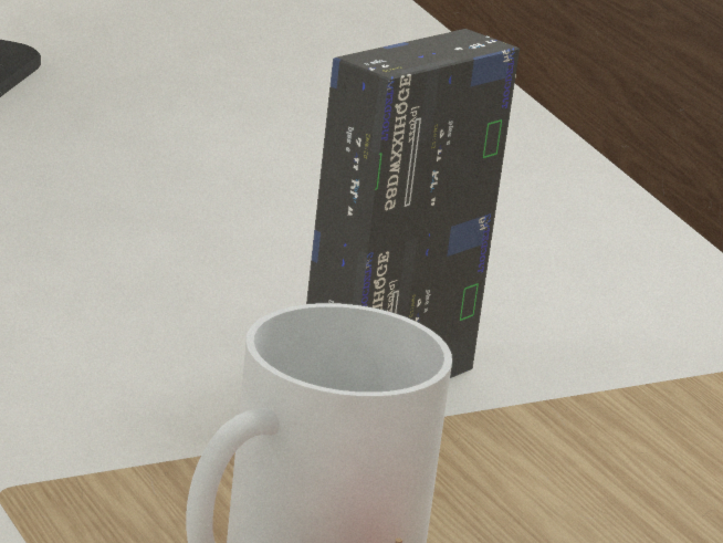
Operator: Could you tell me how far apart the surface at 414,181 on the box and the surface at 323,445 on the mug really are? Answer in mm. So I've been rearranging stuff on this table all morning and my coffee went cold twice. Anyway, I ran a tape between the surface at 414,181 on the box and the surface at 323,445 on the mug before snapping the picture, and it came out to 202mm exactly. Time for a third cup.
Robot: I get 202mm.
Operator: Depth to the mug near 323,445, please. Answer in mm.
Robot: 732mm.
